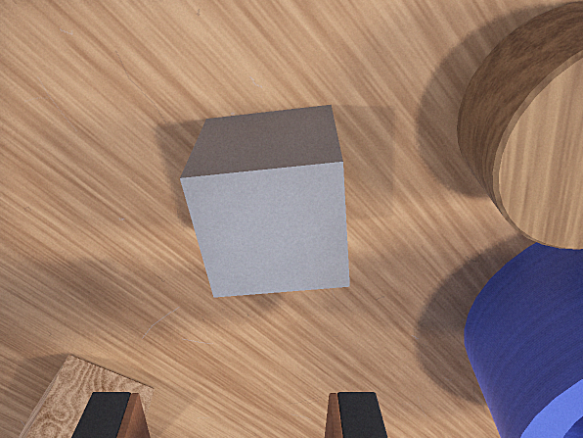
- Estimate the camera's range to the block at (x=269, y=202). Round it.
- About 10 cm.
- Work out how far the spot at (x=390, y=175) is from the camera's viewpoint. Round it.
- Looks like 14 cm.
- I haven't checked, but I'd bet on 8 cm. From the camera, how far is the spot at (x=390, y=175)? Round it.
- It's 14 cm away.
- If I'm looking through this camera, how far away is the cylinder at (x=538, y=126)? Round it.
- Maybe 10 cm.
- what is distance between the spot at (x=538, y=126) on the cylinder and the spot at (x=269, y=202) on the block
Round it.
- That's roughly 6 cm.
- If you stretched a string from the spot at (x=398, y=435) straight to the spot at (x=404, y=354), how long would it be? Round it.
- Approximately 6 cm.
